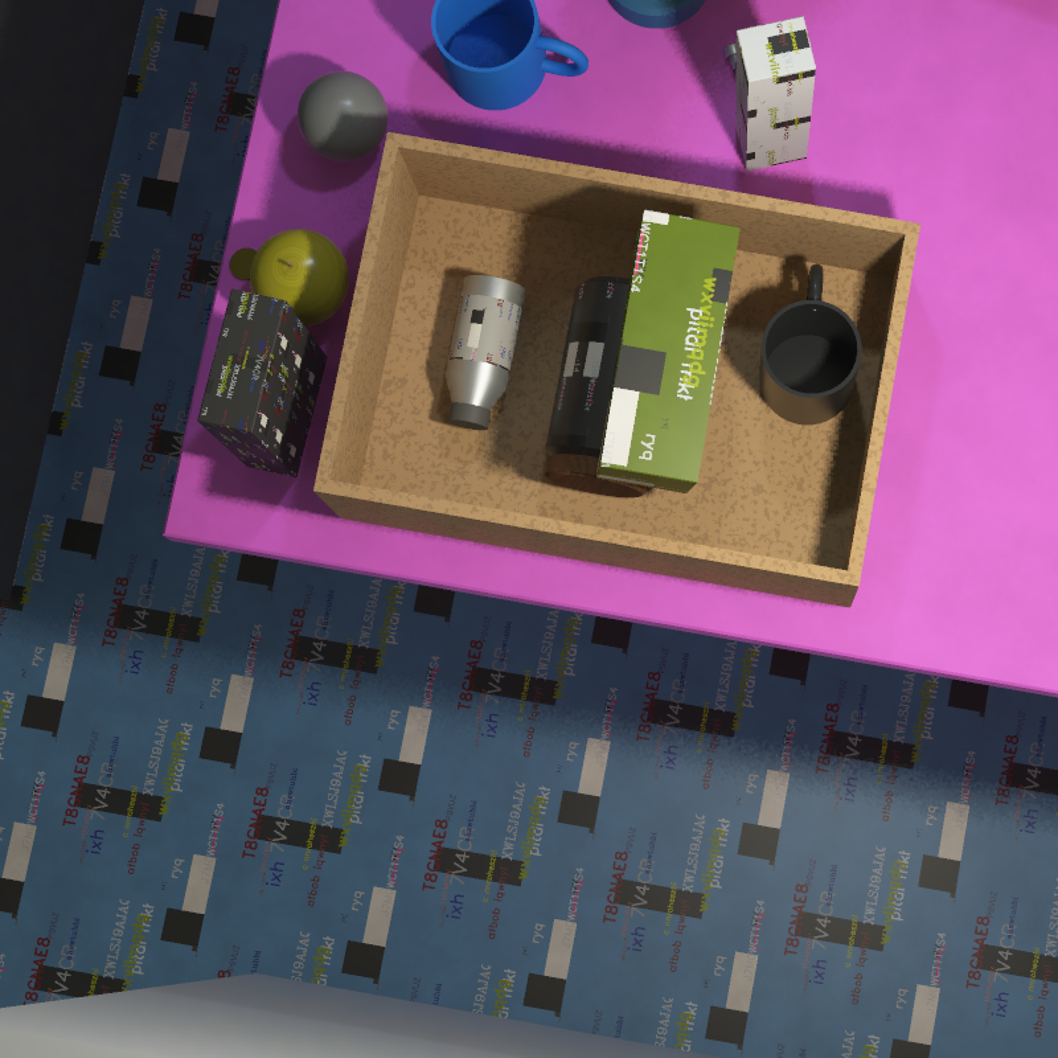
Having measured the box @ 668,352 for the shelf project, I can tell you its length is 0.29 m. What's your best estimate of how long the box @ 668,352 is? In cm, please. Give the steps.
Real span: about 29.0 cm (as stated)
No estimate is needed, so the answer is 29.0 cm.
